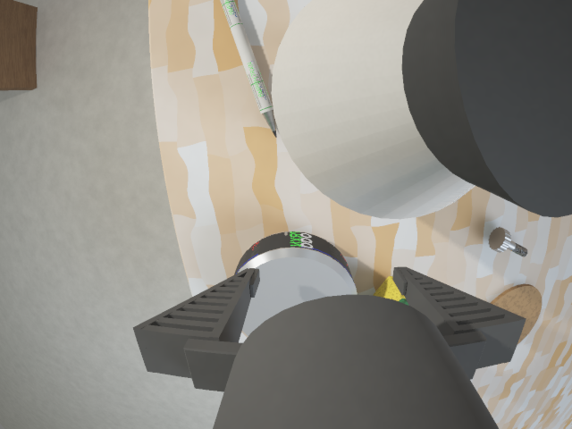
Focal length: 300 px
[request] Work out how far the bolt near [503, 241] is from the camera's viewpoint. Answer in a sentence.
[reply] Its depth is about 18.7 cm.
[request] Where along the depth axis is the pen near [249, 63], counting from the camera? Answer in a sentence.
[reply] The pen near [249, 63] sits about 16.6 cm away.
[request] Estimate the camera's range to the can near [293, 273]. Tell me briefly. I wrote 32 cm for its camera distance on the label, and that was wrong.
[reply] About 17.8 cm.
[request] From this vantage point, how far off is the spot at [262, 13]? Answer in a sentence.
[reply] The depth is 16.2 cm.
